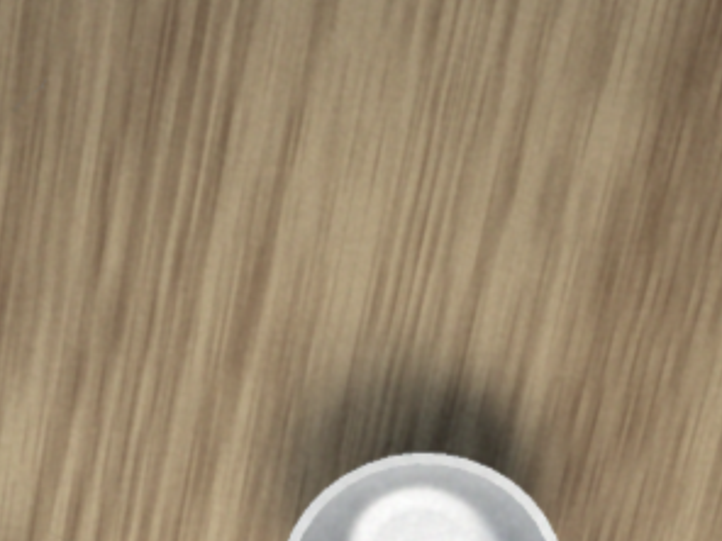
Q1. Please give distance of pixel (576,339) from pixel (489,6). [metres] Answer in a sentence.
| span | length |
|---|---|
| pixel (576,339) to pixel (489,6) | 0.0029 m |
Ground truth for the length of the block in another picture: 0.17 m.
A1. About 0.103 m, going by the photo. Is 0.0029 m a typo?

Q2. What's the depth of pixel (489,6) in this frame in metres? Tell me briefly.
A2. Roughly 0.27 m.

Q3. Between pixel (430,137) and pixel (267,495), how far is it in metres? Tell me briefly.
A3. Roughly 0.123 m in a straight line.

